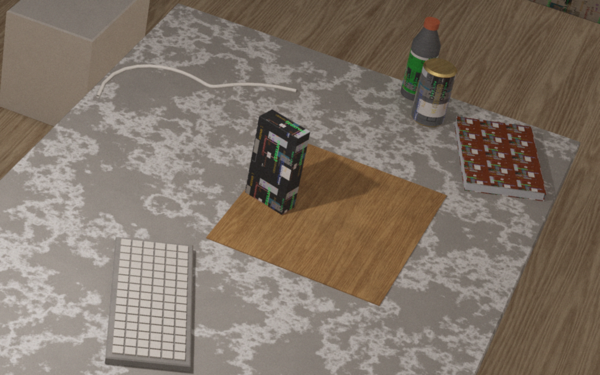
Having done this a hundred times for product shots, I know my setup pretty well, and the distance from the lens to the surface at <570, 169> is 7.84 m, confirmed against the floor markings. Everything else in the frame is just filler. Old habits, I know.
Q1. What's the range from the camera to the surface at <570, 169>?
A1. 7.84 m

